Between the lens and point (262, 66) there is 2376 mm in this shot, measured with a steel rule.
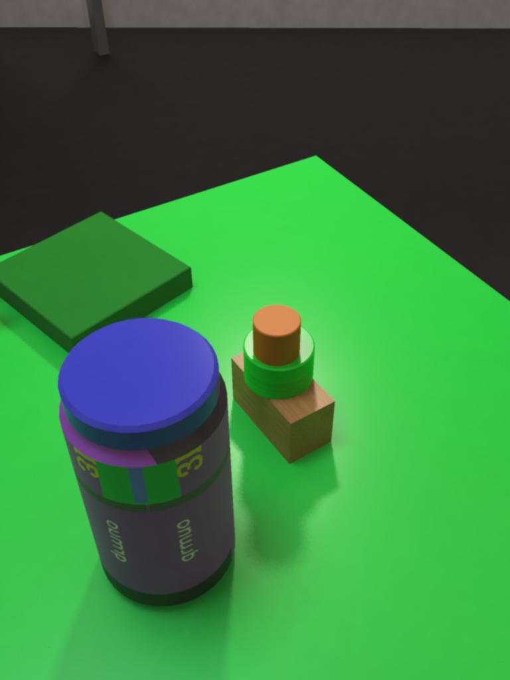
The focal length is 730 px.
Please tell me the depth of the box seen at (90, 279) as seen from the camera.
466 mm
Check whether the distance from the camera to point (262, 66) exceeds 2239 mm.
yep
